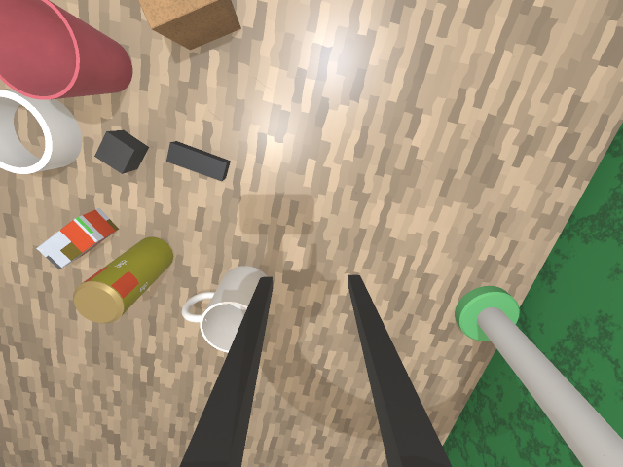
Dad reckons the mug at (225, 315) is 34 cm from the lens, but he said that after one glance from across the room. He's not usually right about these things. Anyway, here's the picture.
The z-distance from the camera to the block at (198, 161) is 38.2 cm.
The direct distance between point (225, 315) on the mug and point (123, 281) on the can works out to 15.3 cm.
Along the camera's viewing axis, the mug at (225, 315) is 44.8 cm out.
